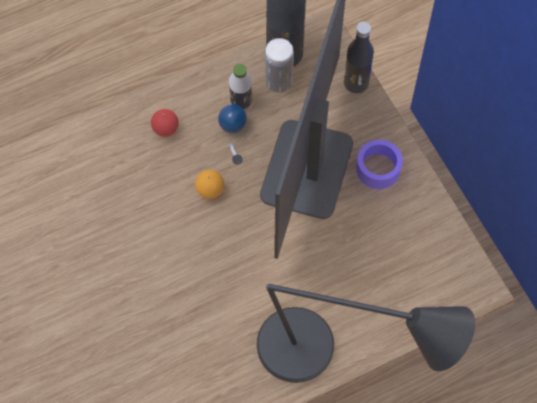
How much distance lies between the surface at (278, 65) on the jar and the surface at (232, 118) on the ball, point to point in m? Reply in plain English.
Straight-line distance, the surface at (278, 65) on the jar to the surface at (232, 118) on the ball: 0.16 m.
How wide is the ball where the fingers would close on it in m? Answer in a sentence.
In reality, the ball is 0.06 m wide.
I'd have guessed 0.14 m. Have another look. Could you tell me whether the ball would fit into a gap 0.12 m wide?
yes
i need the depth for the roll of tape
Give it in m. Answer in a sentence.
The roll of tape has a depth from the camera of 2.67 m.
